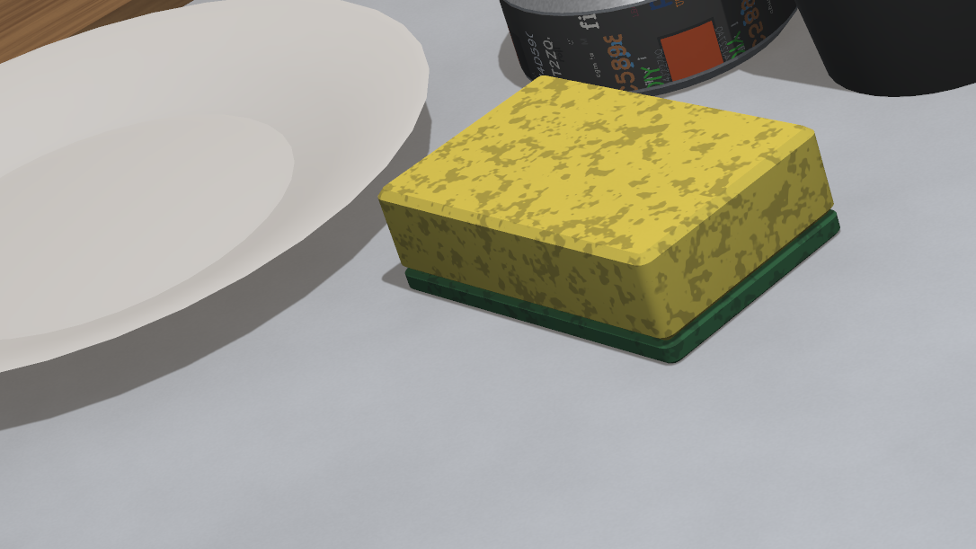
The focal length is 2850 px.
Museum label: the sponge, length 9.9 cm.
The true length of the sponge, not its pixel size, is 9.9 cm.
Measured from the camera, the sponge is 61.9 cm away.
